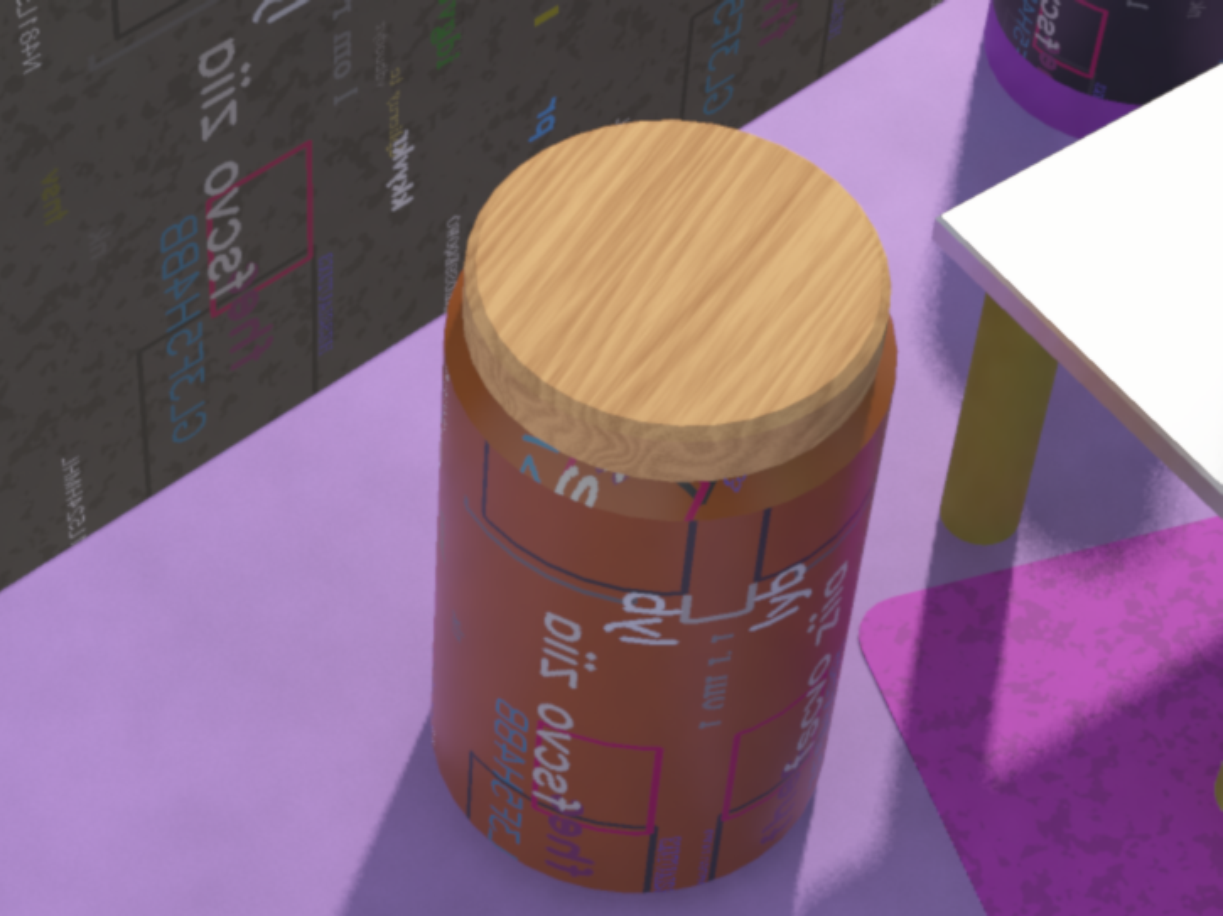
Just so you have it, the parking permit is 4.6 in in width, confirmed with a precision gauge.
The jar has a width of 3 in.
